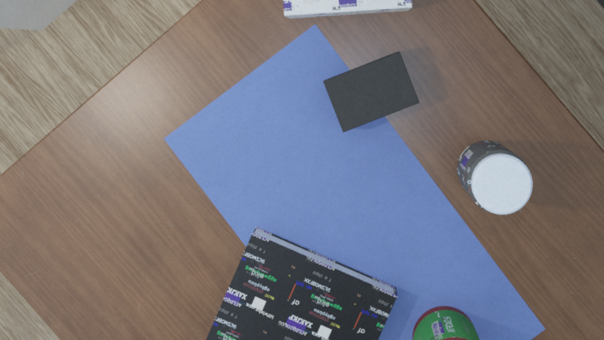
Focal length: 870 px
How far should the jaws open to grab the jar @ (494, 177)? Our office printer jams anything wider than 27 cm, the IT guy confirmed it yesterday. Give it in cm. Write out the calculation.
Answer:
Depth ≈ 80.5 cm
Edge pixels: (472, 199), (516, 155)
Span in pixels = √((516 − 472)² + (199 − 155)²) = 62 px
Physical span = depth × span in pixels ÷ focal length = 80.5 × 62 ÷ 870 = 5.7 cm
